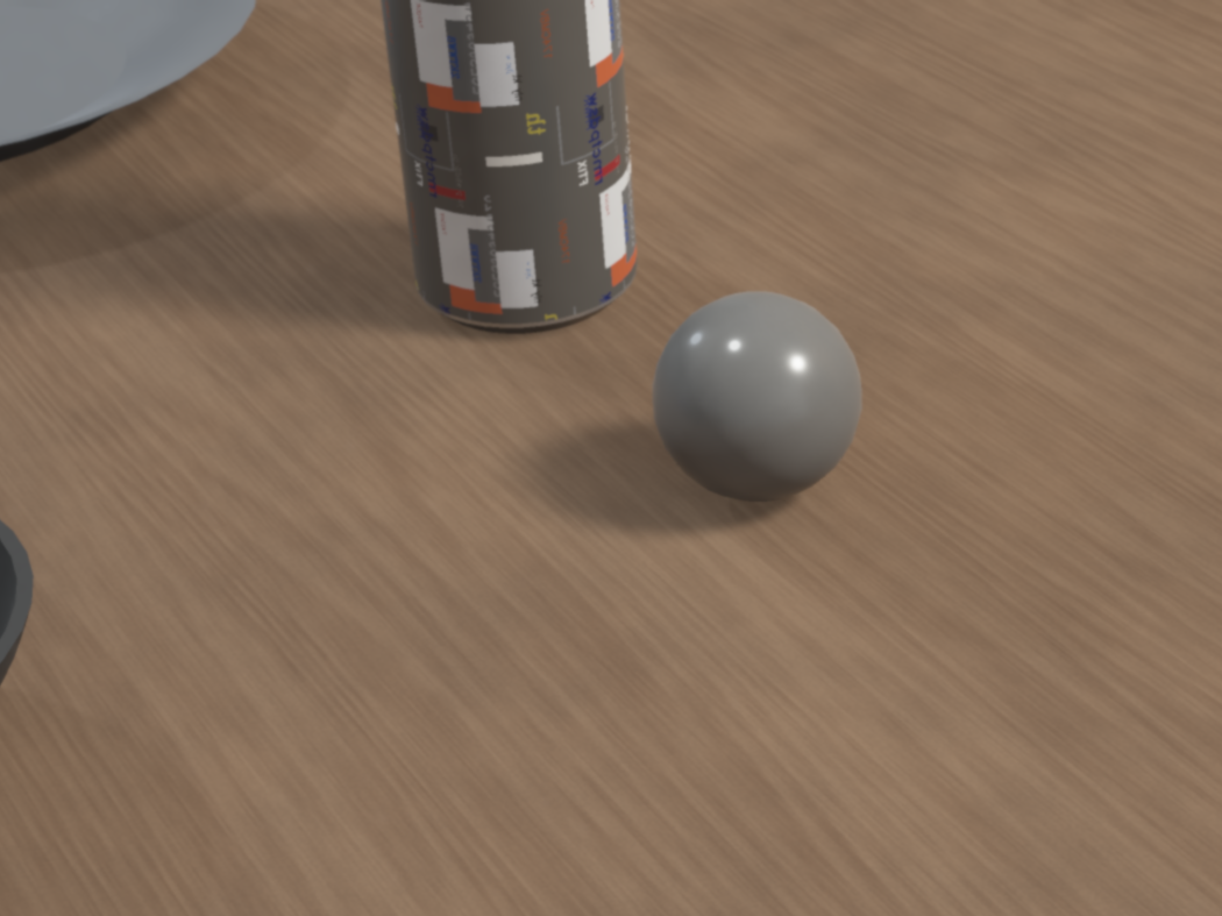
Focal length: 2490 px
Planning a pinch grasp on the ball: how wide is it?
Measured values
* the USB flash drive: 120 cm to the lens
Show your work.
Distance ≈ 49.8 cm
Edge pixels: (683, 471), (830, 324)
Size in the image = √((830 - 683)² + (471 - 324)²) = 208 px
Real size = distance · size in the image / focal length = 49.8 · 208 / 2490 = 4.2 cm
